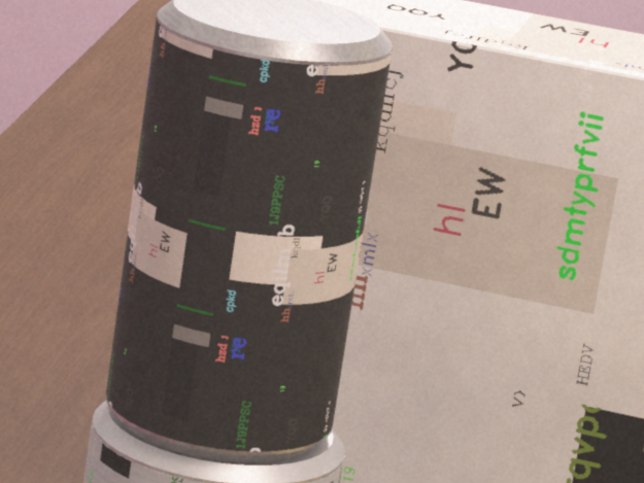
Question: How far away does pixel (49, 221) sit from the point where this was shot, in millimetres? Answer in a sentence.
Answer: Pixel (49, 221) sits 1401 millimeters from the camera.

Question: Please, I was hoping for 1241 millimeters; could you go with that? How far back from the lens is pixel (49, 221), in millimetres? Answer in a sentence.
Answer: The depth of pixel (49, 221) is 1401 millimeters.

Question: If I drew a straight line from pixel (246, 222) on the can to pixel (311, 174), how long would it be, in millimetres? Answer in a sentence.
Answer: Pixel (246, 222) on the can and pixel (311, 174) are 22 millimeters apart.

